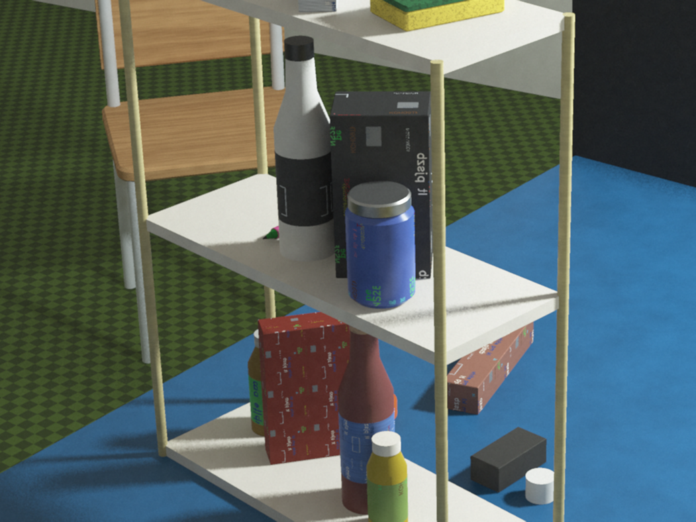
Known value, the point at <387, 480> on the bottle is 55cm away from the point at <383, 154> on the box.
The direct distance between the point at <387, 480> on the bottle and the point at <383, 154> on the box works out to 55cm.
